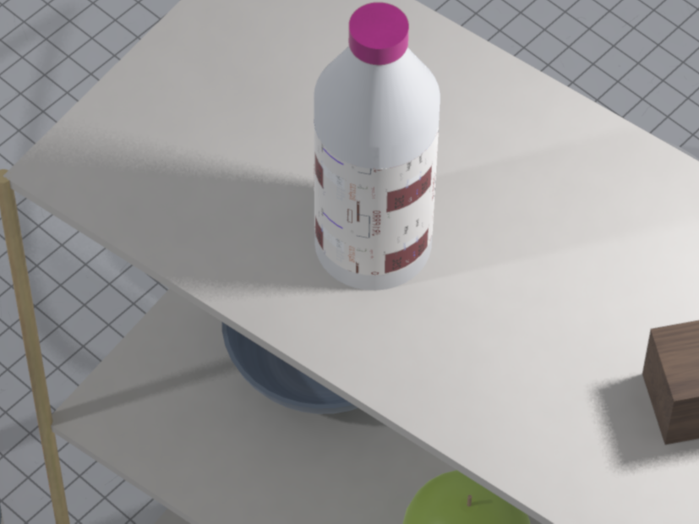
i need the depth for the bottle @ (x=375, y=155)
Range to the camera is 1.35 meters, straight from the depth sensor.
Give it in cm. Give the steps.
Depth ≈ 135.0 cm (your figure)
Answer: 135.0 cm
